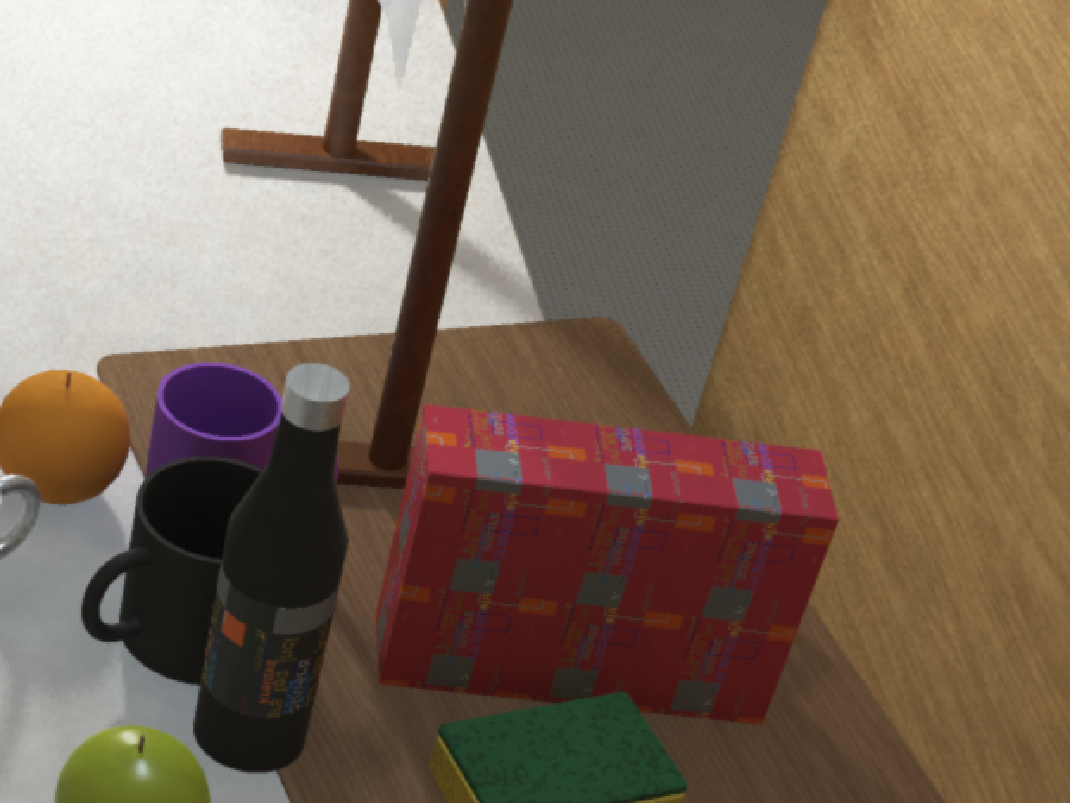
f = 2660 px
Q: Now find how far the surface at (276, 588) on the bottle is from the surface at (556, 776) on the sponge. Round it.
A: 0.2 m
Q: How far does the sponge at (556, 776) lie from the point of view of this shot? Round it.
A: 1.4 m
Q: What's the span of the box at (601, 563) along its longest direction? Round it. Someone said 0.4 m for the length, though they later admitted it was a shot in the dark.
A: 0.2 m
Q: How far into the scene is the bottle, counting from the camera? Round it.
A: 1.3 m
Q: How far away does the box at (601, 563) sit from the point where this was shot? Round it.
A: 1.4 m
